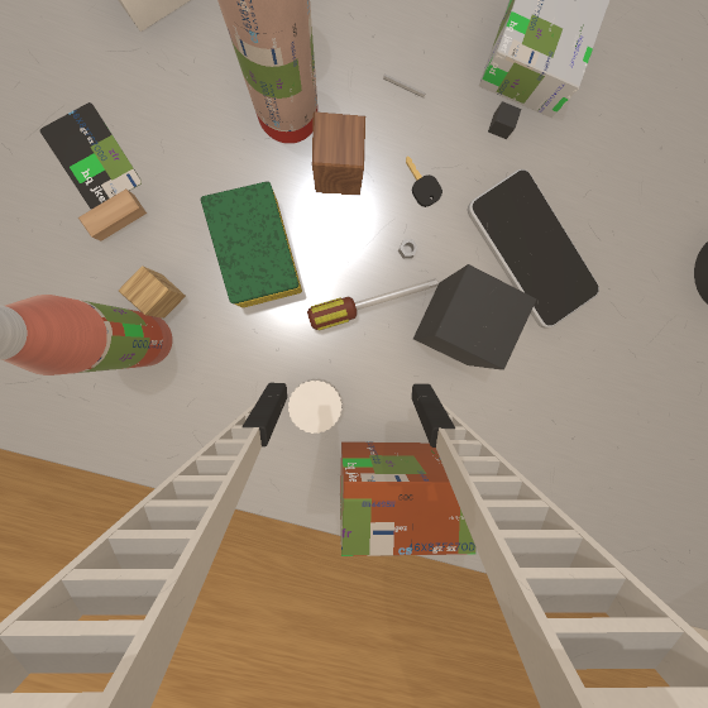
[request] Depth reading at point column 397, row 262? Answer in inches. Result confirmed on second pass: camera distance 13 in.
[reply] 13 in
